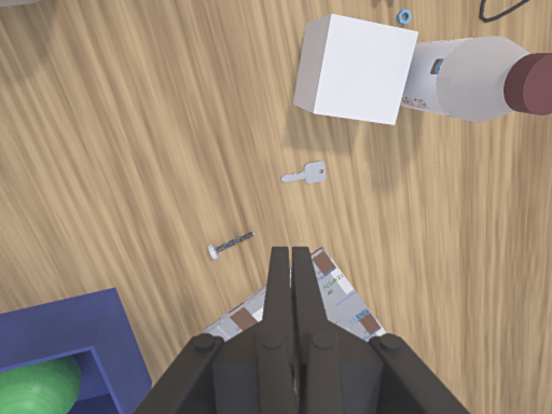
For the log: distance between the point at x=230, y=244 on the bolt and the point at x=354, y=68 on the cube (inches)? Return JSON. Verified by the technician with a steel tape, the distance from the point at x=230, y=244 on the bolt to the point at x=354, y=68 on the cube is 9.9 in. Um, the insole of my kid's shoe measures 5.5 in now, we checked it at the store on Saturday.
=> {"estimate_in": 9.9}
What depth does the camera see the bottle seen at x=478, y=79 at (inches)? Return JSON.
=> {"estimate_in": 11.5}
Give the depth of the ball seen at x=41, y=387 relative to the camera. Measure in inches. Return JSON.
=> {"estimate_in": 16.3}
